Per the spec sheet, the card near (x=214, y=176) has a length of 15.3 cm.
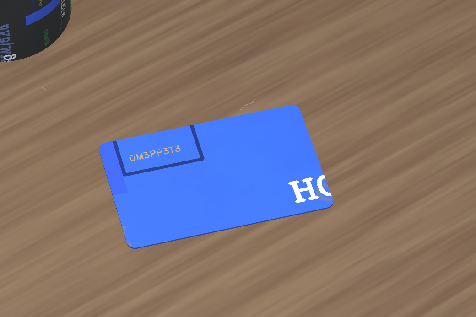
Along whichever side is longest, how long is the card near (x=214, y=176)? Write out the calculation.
Physical size = 15.3 cm (from the question)
There's nothing to calculate: the length is 15.3 cm.
